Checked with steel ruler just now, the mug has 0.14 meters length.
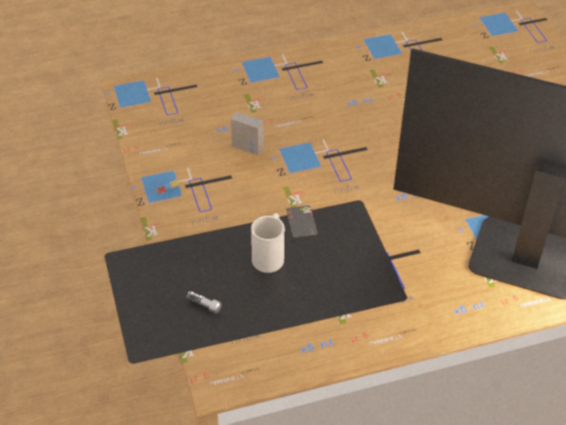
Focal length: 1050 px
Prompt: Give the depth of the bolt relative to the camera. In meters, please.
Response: 2.52

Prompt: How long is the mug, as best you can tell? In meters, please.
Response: 0.14

